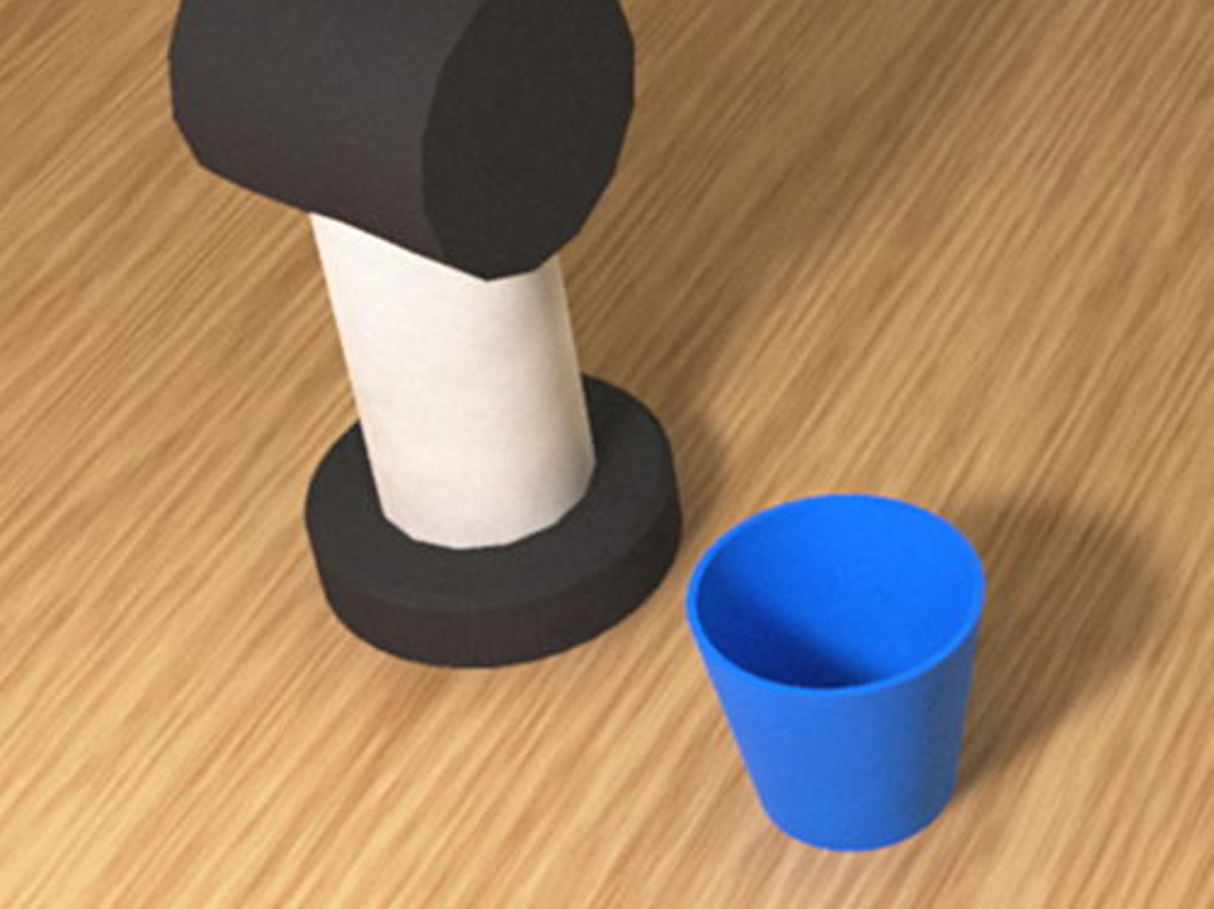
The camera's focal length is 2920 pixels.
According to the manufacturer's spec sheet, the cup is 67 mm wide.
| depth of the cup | 772 mm. |
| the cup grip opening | 67 mm. |
